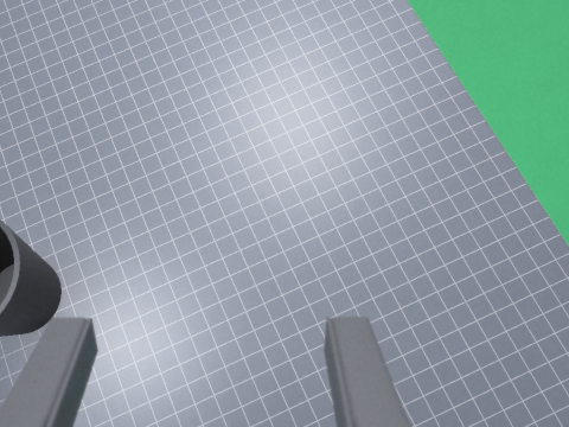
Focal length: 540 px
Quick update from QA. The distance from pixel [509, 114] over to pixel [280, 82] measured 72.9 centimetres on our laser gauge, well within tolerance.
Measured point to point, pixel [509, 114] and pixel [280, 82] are 72.9 centimetres apart.
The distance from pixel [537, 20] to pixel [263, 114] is 86.5 centimetres.
